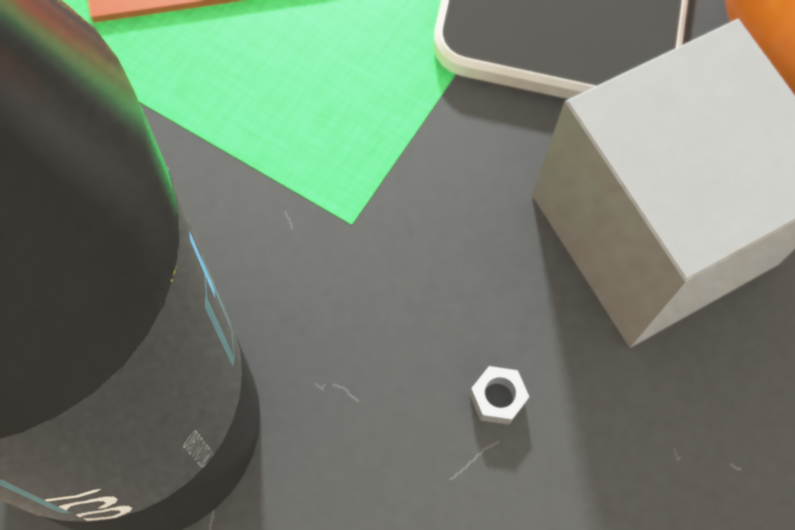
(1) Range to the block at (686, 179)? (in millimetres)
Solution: 230 millimetres
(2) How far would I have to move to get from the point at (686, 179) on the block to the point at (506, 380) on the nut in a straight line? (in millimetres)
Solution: 69 millimetres
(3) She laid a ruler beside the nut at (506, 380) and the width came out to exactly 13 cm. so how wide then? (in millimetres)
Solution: Roughly 13 millimetres. The 13 cm figure must have the wrong number or unit.
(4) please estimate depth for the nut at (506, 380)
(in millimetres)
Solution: 259 millimetres
